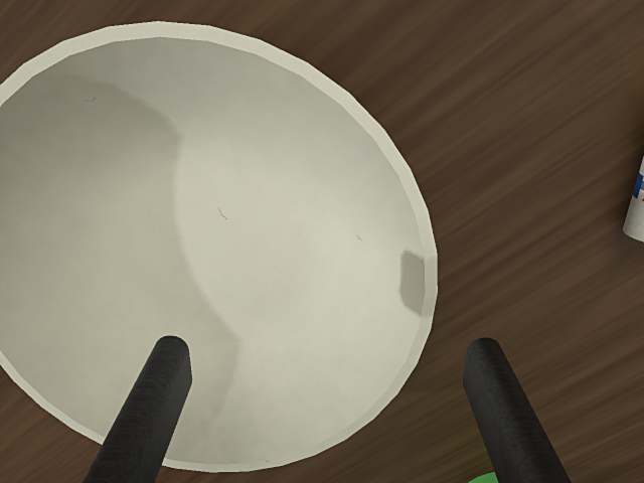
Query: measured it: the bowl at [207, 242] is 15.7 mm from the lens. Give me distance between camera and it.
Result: It looks closer to 15.7 cm, so I'd double-check that 15.7 mm.
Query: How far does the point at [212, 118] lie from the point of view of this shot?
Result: Estimated at 14 cm.
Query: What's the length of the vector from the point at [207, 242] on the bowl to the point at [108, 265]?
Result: approx 3.2 cm
